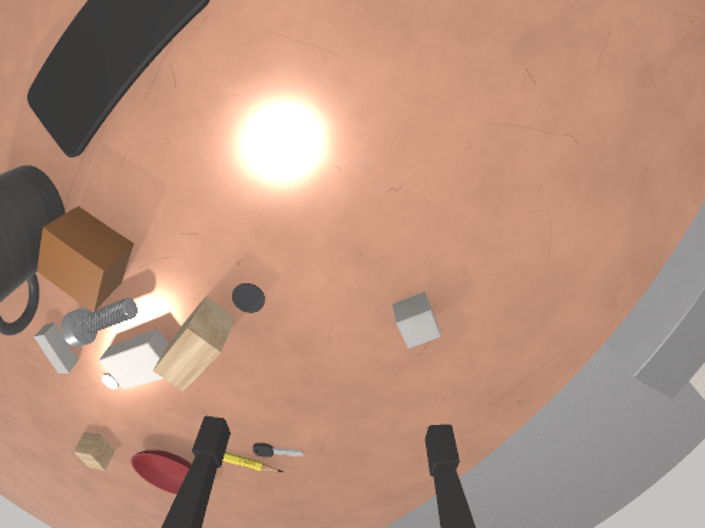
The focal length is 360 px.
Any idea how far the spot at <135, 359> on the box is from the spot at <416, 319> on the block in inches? 8.6 inches.
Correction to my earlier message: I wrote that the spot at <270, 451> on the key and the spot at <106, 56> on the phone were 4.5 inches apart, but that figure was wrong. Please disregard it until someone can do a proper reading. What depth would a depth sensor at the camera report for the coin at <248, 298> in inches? 9.5 inches.
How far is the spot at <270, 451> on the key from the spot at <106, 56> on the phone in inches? 14.1 inches.
